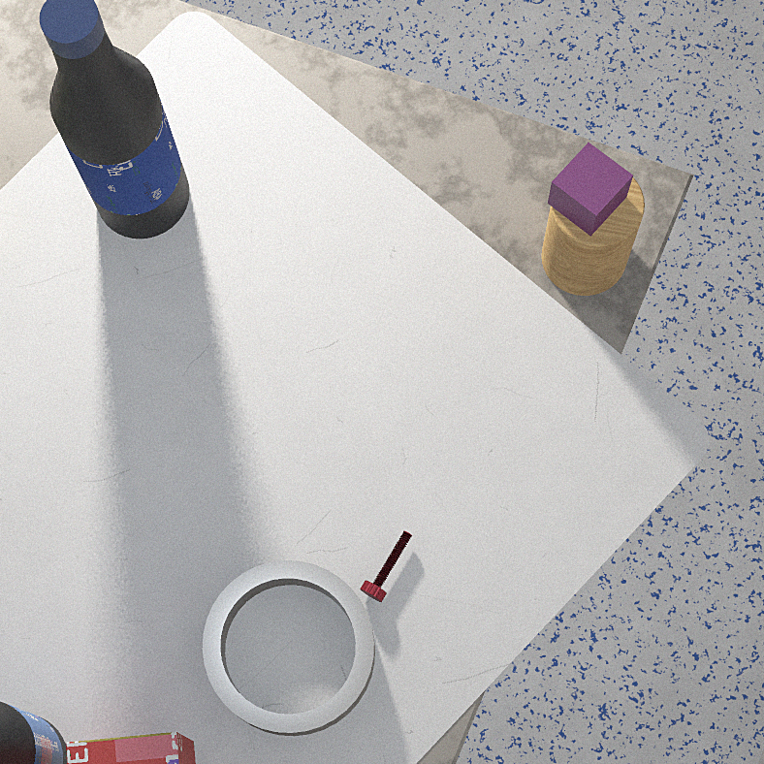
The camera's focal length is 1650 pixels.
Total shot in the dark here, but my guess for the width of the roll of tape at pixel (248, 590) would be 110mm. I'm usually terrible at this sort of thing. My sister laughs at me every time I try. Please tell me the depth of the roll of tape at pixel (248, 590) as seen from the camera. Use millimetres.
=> About 938mm from the camera.
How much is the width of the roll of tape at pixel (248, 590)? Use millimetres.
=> 96mm, roughly.
